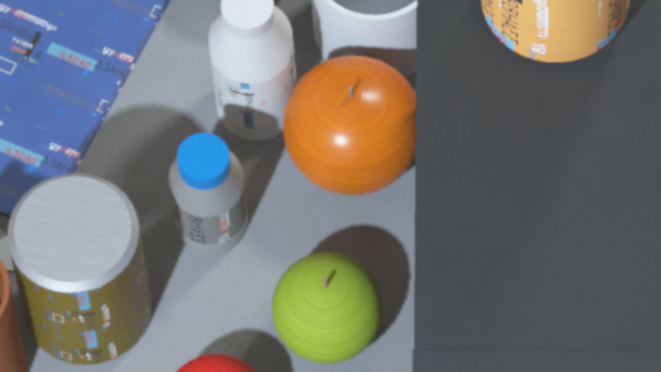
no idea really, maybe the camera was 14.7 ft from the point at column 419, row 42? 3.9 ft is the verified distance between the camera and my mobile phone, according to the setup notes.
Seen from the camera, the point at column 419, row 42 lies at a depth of 6.9 ft.
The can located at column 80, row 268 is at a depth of 8.3 ft.
